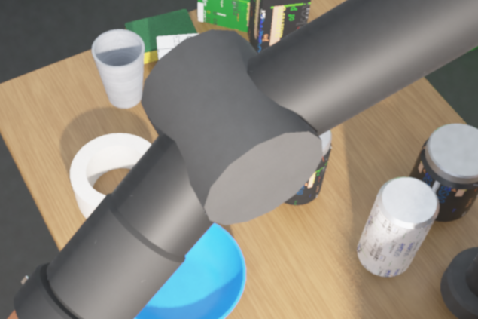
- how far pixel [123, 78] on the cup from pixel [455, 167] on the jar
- Approx. 16.7 inches
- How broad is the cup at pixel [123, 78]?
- Approx. 2.3 inches
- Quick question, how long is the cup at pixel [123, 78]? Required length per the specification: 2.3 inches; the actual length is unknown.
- Approx. 3.9 inches
